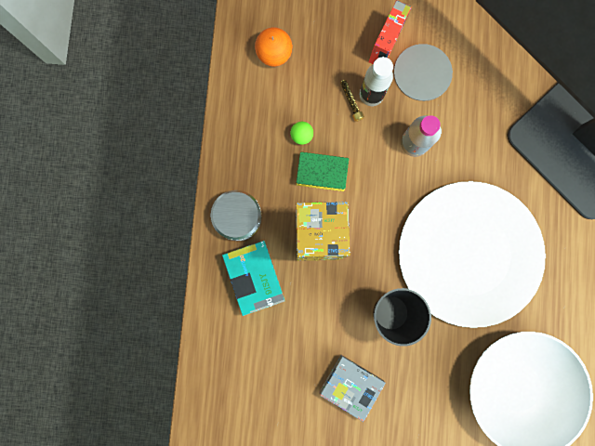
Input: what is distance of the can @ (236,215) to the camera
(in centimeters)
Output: 92.2
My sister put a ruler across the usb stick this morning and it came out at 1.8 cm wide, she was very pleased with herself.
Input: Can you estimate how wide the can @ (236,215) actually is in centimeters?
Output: 8.5
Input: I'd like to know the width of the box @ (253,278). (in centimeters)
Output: 7.3
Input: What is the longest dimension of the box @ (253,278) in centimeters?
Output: 10.6
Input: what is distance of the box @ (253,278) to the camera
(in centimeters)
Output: 91.4
